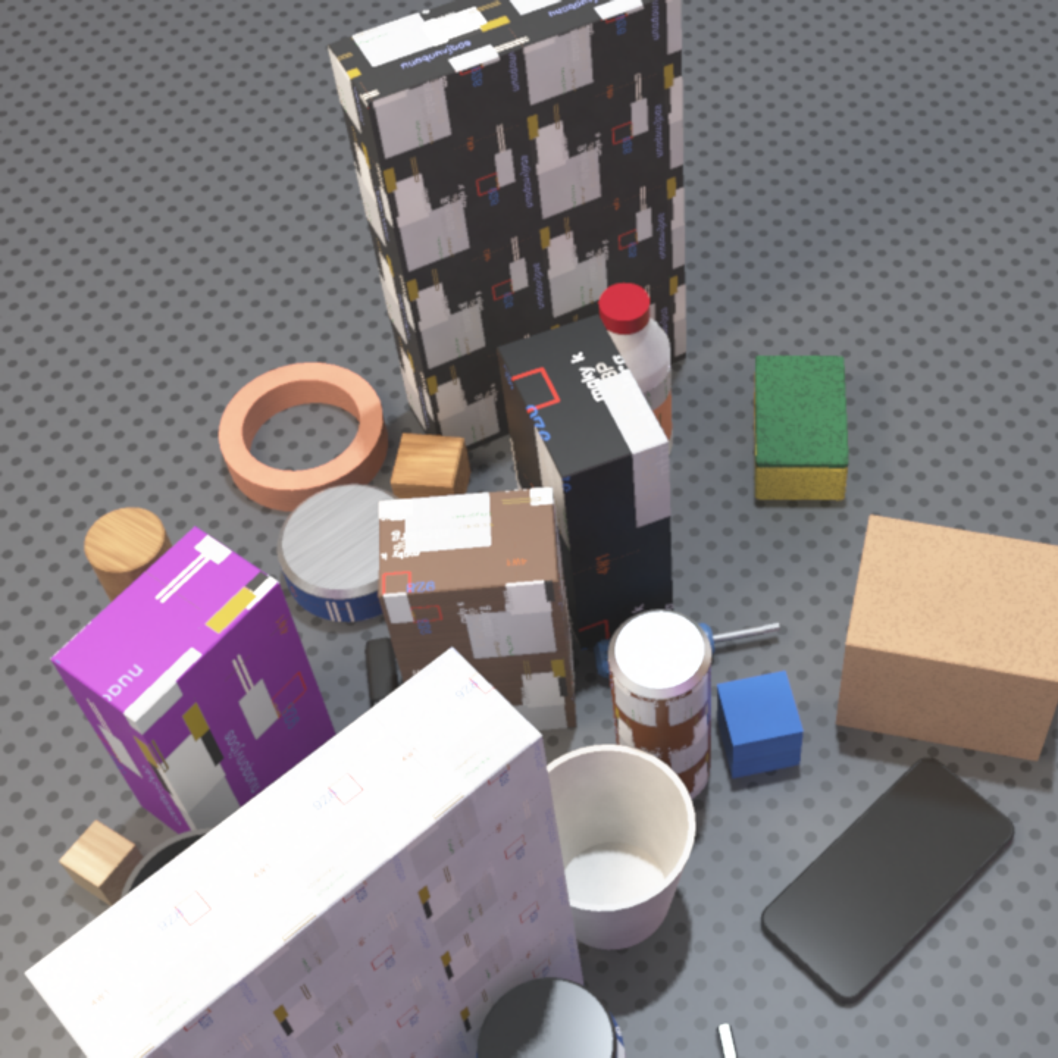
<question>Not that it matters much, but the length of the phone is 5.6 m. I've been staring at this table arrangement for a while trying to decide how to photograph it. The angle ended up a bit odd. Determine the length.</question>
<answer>5.6 m can't be right. It looks like about 5.6 inches.</answer>
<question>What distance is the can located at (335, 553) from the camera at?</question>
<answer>40.2 inches</answer>
